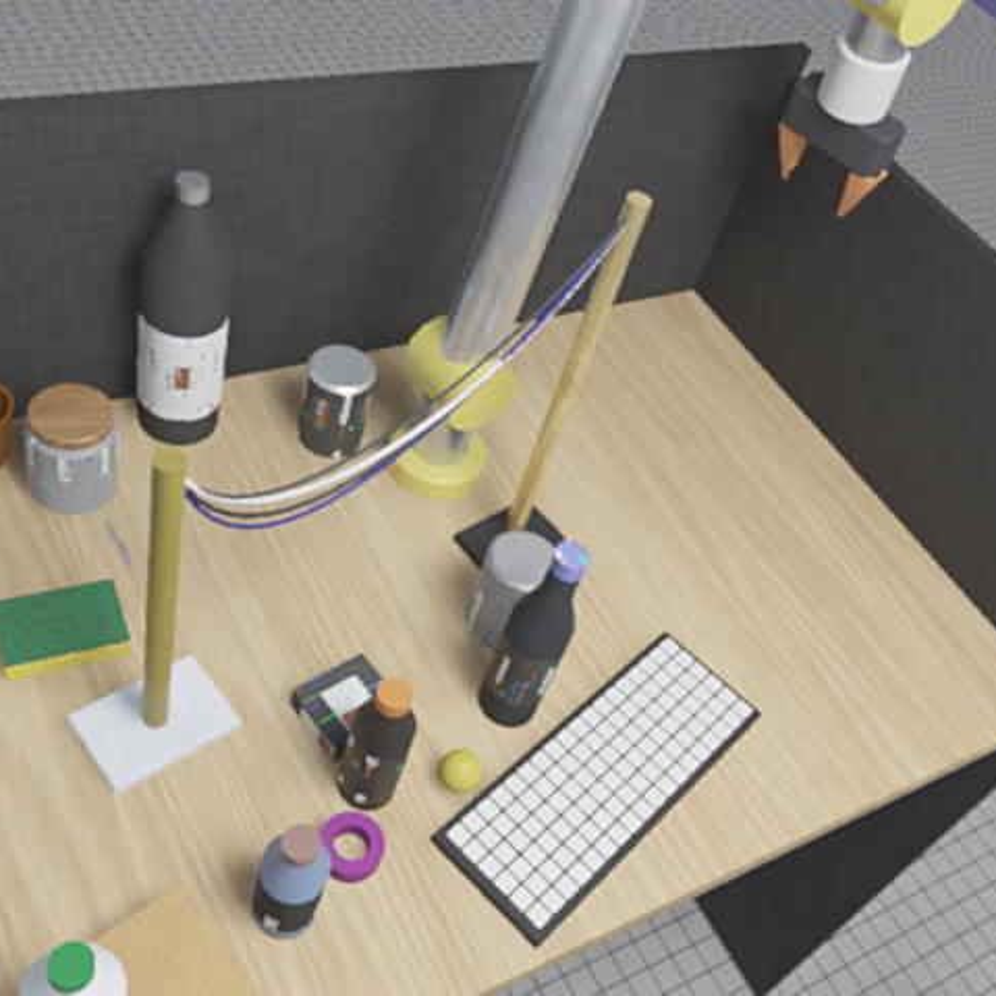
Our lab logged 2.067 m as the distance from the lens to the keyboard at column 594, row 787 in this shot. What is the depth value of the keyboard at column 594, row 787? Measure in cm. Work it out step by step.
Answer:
Distance from the camera ~ 206.7 cm, as given
There's nothing to calculate: the depth is 206.7 cm.
